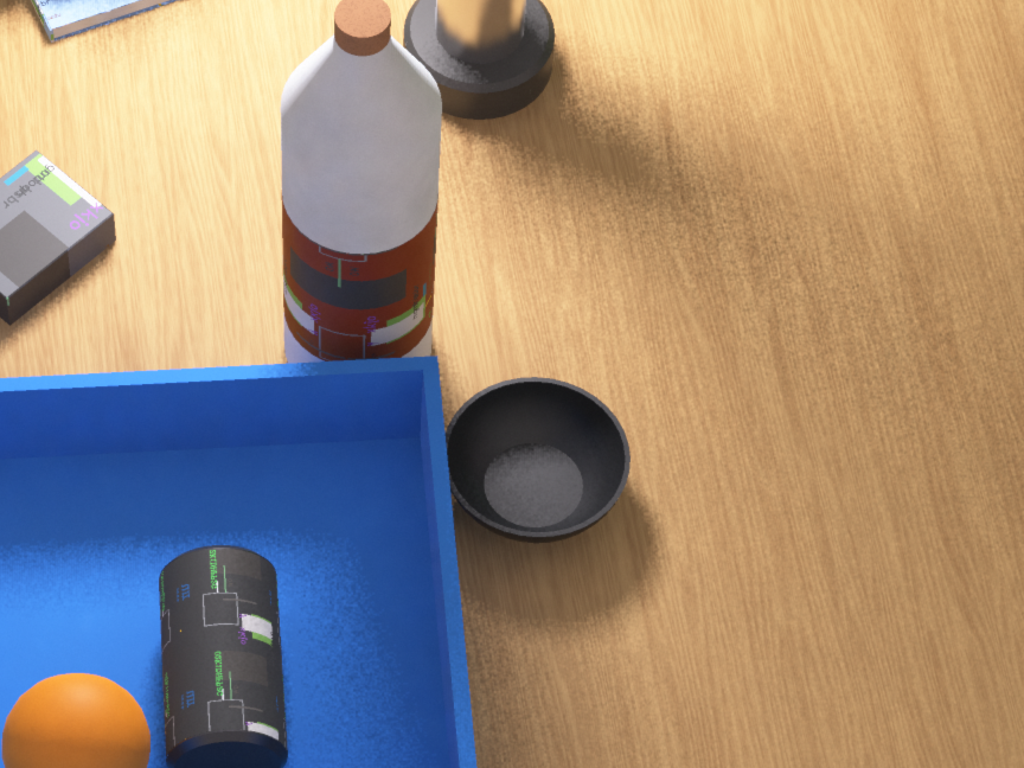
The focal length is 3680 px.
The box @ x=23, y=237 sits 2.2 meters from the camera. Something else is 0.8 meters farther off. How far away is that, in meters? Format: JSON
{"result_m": 3}
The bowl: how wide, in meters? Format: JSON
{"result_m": 0.1}
